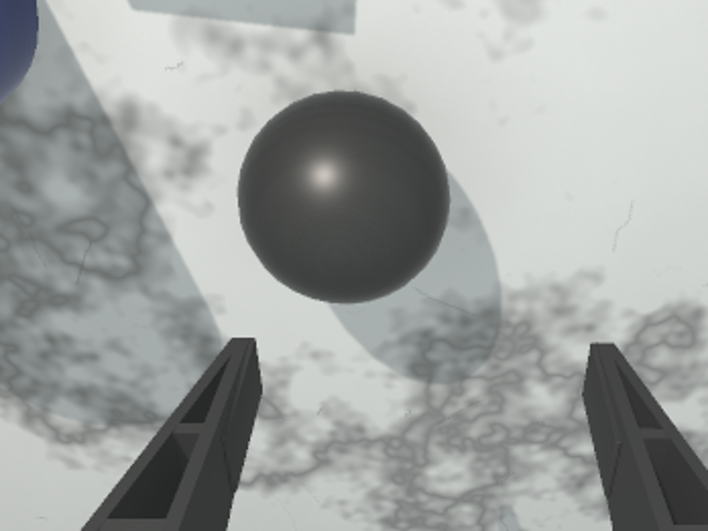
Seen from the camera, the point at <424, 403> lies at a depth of 30.3 cm.
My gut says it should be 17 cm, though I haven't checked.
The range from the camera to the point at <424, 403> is 30.3 cm.
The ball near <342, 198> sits 19 cm from the camera.
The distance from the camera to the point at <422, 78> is 22.6 cm.
